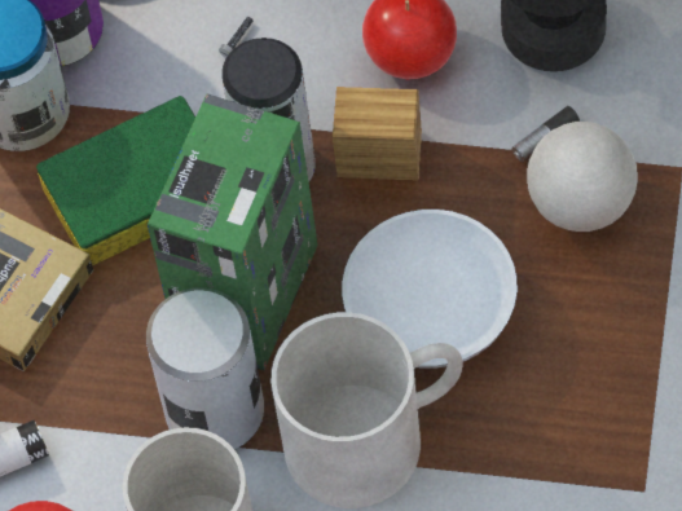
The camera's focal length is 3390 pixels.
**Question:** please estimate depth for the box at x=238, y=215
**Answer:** The range from the camera to the box at x=238, y=215 is 2.13 metres.

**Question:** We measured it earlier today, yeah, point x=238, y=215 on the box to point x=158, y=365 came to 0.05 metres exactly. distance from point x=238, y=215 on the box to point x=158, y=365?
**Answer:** The segment joining point x=238, y=215 on the box and point x=158, y=365 has a length of 0.05 metres.

